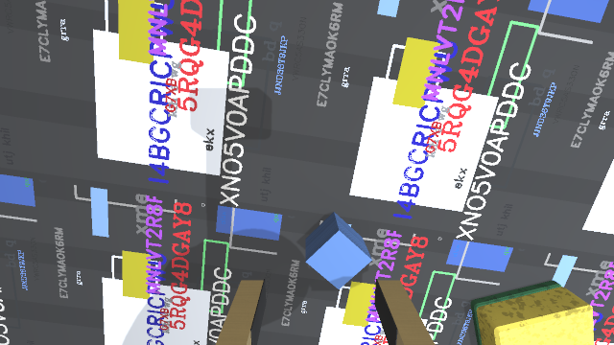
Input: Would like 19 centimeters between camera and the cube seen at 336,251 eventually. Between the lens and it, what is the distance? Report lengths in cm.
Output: Around 15cm.
